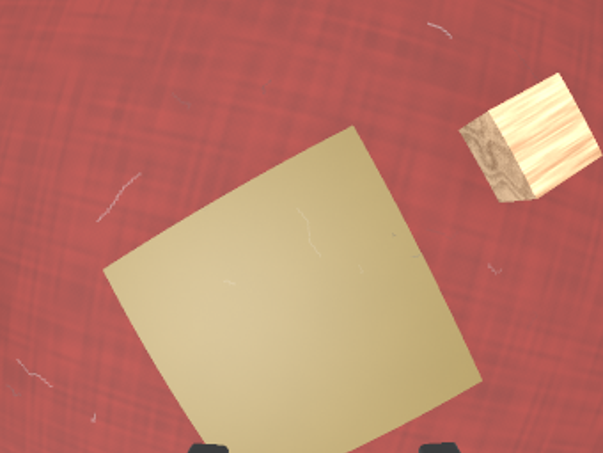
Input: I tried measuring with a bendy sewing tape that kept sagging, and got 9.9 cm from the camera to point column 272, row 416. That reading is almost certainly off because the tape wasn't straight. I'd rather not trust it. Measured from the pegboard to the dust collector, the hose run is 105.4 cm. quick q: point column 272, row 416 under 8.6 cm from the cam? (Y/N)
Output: N.
